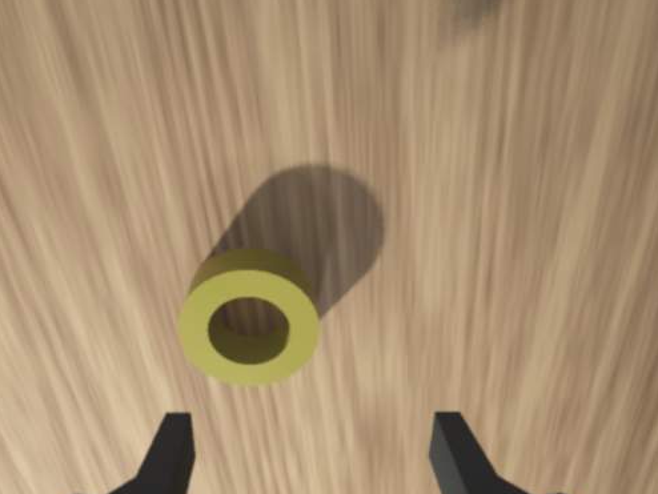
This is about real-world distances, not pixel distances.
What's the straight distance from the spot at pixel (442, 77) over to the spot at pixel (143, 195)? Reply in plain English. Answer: About 11 cm, straight-line.
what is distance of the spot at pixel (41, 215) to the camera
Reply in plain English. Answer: It's roughly 17 cm from the lens.
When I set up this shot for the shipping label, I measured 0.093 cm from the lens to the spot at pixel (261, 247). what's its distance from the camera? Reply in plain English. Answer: About 19 cm, going by the photo. Is 0.093 cm a typo?
